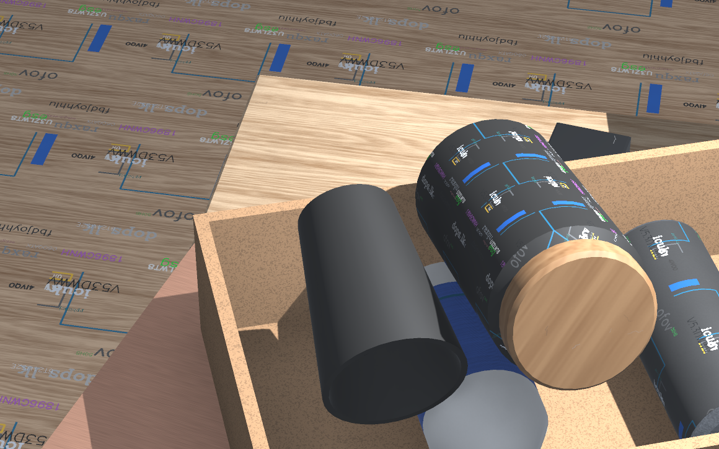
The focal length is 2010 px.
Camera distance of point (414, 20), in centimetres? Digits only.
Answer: 241.4
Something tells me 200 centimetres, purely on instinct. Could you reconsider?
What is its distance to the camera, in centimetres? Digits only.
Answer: 241.4
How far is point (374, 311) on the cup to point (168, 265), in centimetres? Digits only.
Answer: 121.9
